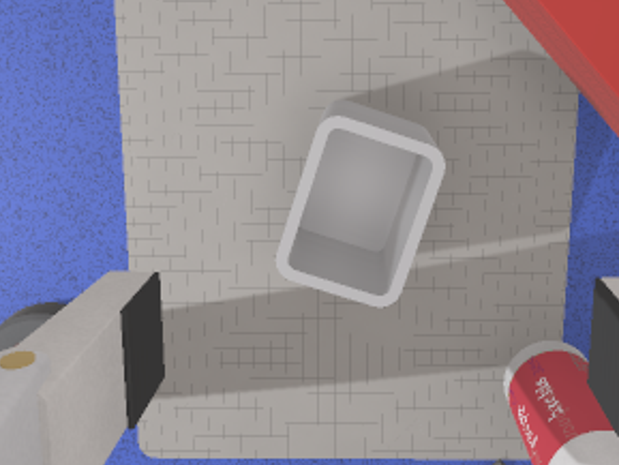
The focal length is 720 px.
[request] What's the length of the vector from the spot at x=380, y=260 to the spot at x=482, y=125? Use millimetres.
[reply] 108
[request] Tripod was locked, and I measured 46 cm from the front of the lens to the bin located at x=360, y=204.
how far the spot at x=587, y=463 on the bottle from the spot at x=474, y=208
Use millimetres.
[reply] 166
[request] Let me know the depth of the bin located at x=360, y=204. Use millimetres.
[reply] 460
